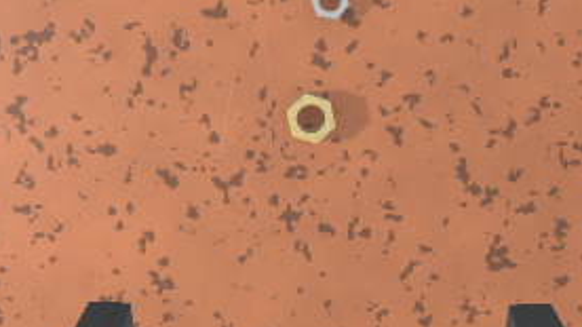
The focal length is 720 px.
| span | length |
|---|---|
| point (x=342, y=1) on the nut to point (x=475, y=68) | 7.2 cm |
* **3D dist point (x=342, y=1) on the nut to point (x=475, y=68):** 7.2 cm
